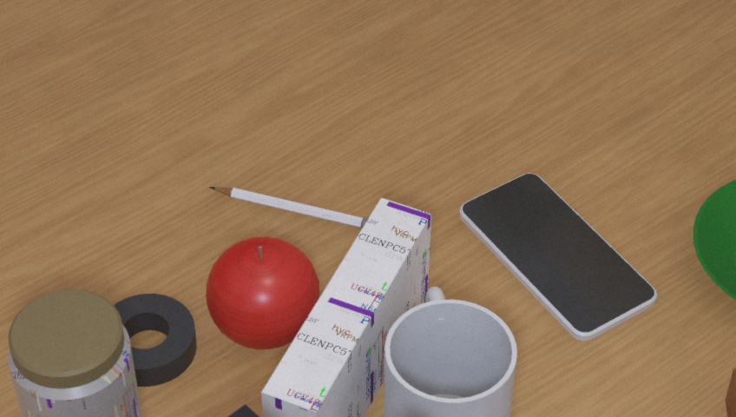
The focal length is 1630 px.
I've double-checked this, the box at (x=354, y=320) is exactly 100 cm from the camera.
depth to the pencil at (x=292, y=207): 118.3 cm
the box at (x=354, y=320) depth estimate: 100 cm
